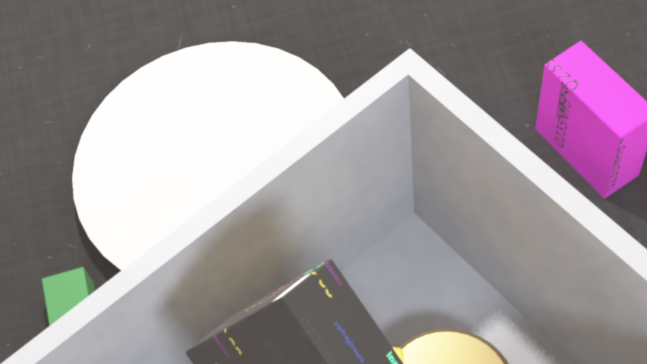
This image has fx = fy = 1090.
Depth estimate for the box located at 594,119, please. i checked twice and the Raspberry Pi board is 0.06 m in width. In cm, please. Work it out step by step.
Actual span ≈ 9.5 cm
Endpoints: (544, 68), (641, 165)
Apparent span = √((641 − 544)² + (165 − 68)²) = 137 px
Distance from the camera = focal length × actual span ÷ apparent span = 1090 × 9.5 ÷ 137 = 75.6 cm
